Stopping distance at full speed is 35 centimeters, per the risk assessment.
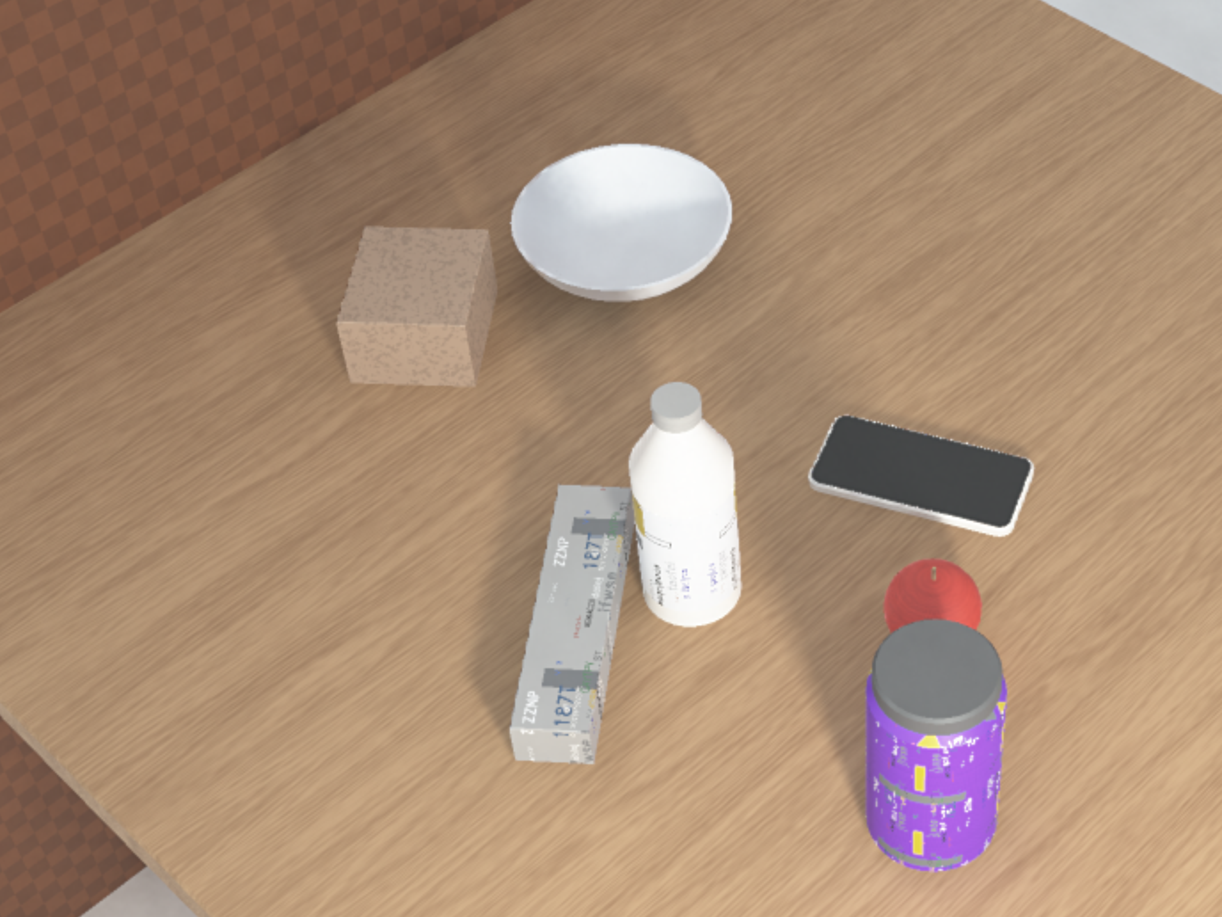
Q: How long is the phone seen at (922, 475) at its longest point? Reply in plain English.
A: Around 14 centimeters, longest side.
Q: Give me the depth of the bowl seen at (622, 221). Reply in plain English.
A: Its depth is about 170 centimeters.
